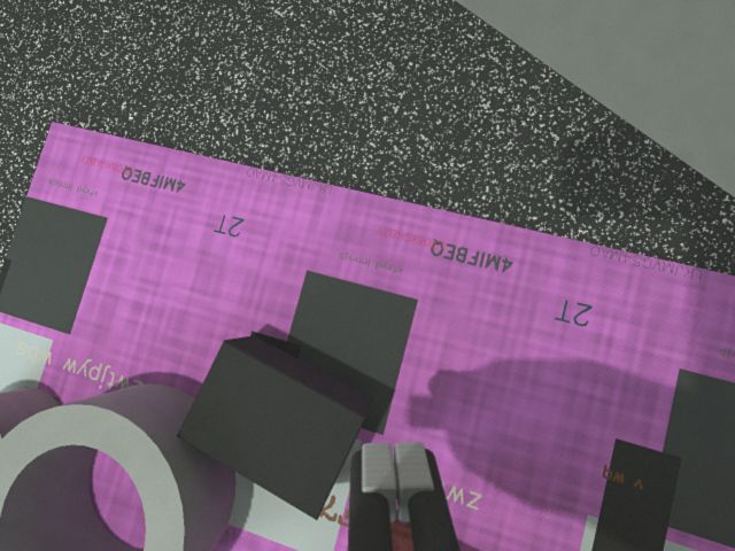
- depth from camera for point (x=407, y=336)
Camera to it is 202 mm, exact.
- 202 mm
